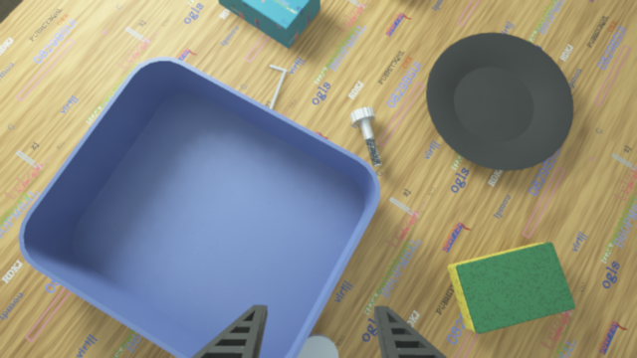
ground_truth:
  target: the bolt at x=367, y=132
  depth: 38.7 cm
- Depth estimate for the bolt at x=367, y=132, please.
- 38.7 cm
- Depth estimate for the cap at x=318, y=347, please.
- 34.6 cm
